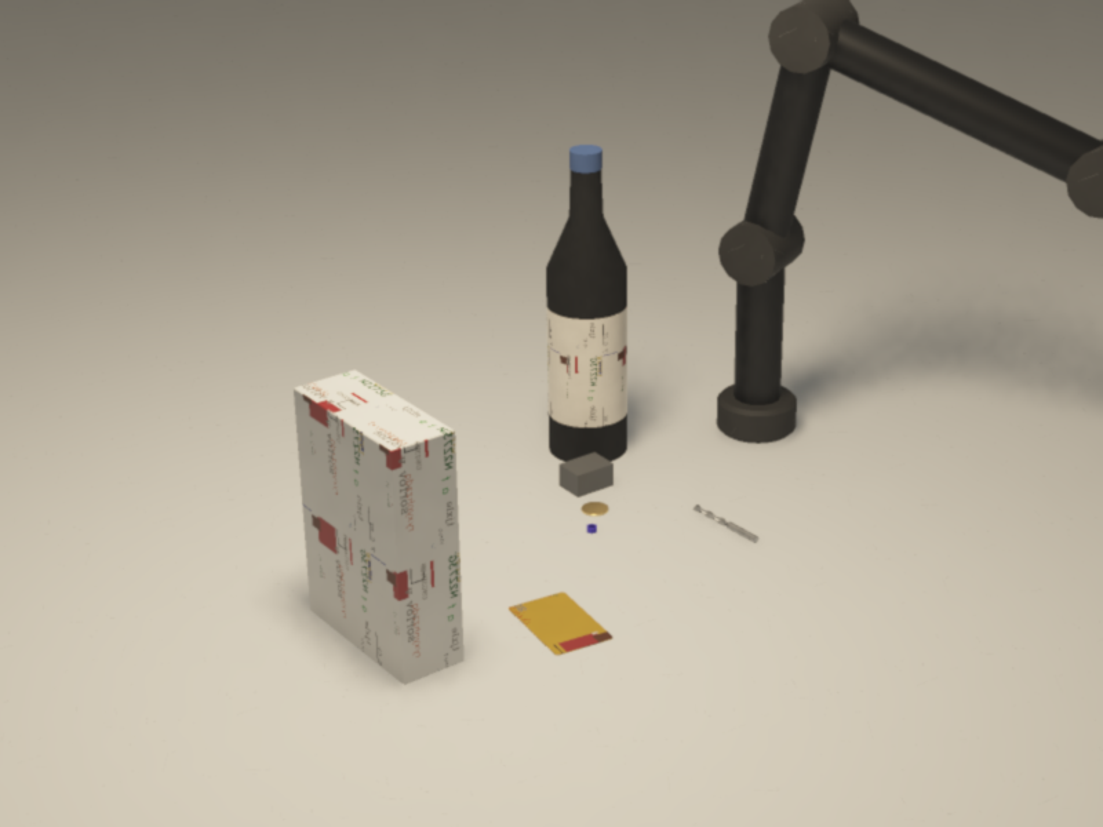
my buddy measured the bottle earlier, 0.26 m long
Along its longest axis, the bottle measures 0.26 m.
